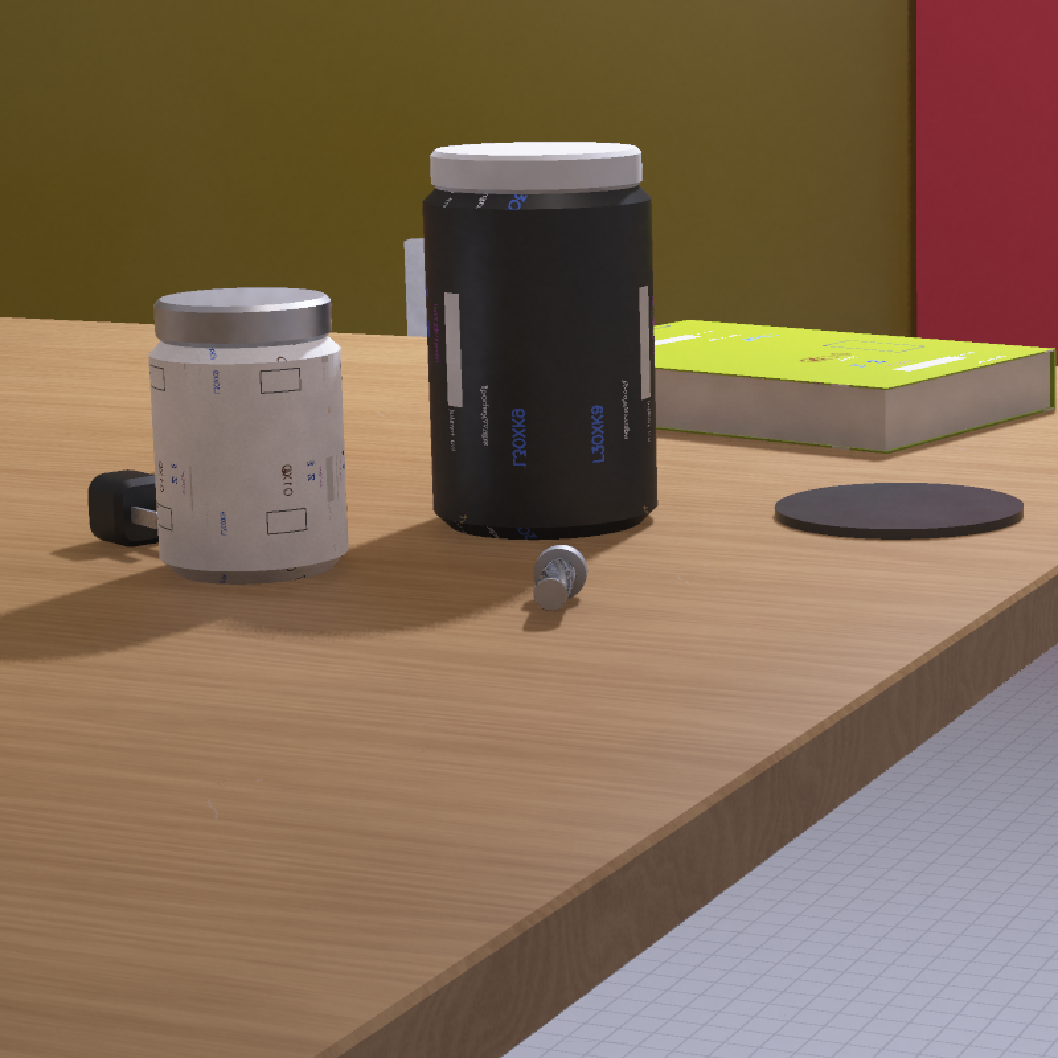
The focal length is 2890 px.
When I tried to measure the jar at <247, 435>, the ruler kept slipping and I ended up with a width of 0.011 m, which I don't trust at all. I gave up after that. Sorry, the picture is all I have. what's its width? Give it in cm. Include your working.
Distance from the camera ≈ 105.1 cm
Opposite edges: (153, 440), (343, 431)
Size in pixels = √((343 - 153)² + (440 - 431)²) = 190 px
True size = distance from the camera · size in pixels / focal length = 105.1 · 190 / 2890 = 6.9 cm
